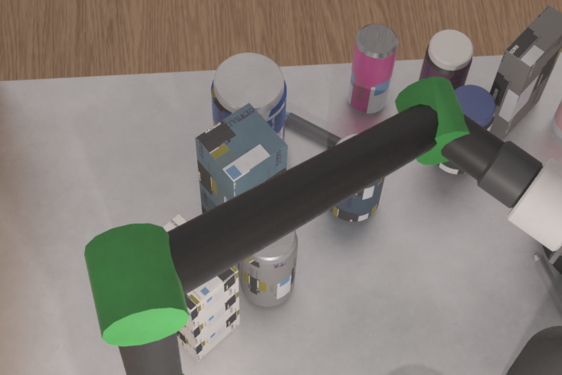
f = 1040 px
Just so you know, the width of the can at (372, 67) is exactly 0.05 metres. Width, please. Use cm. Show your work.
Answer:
Physical size ≈ 5.0 cm (as stated)
Answer: 5.0 cm
